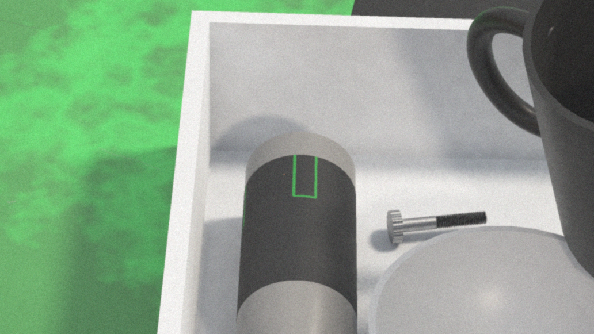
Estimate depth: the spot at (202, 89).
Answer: 74 cm
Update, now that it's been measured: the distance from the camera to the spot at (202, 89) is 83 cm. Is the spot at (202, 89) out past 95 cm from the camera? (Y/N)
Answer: N
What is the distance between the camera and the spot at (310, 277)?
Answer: 78 cm
